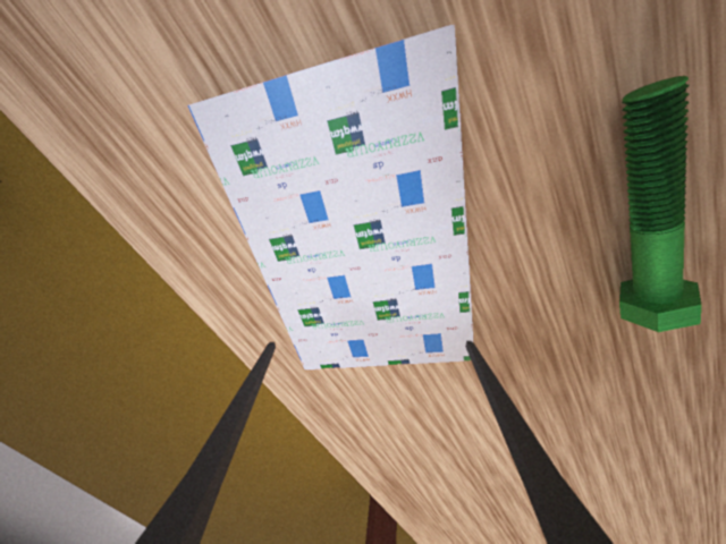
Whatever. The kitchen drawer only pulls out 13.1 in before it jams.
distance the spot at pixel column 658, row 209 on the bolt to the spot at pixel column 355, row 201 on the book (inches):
5.7
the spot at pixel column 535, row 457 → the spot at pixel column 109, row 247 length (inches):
73.7
